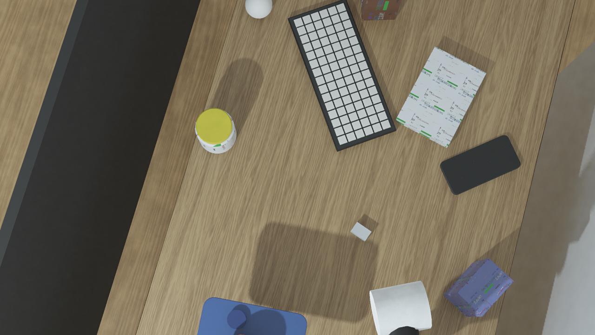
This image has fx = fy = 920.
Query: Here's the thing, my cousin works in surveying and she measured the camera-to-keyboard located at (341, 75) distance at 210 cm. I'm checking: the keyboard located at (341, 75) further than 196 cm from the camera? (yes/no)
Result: yes
